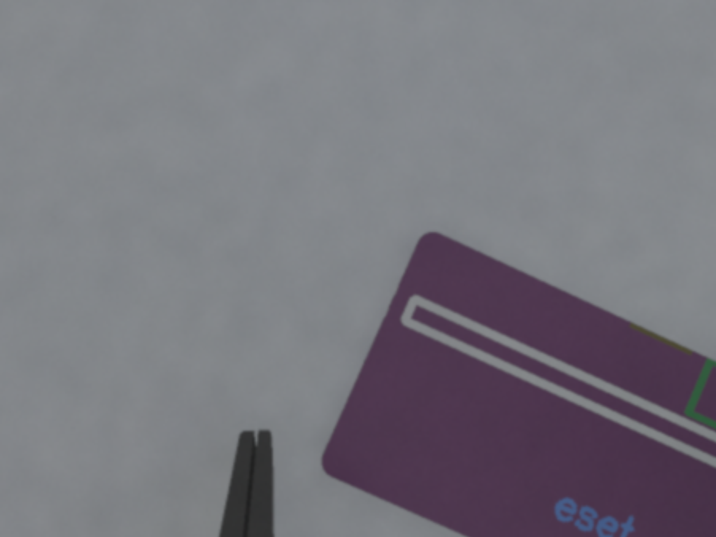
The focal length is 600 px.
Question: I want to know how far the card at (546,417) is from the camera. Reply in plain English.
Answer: The depth of the card at (546,417) is 12.8 cm.

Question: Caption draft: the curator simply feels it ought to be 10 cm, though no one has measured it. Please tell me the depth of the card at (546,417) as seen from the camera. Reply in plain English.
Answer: Measured from the camera, the card at (546,417) is 12.8 cm away.

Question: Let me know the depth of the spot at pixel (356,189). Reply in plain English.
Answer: In camera coordinates, the spot at pixel (356,189) has a depth of 12.3 cm.

